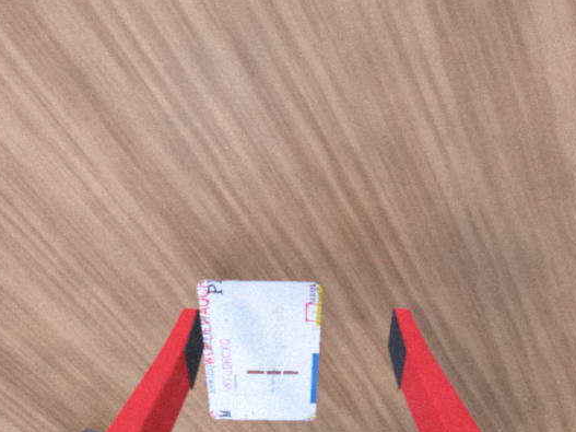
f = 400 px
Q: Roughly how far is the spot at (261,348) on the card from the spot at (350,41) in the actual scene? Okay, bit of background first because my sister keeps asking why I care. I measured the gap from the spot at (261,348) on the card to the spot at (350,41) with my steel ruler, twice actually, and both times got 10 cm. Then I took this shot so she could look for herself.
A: 10 cm
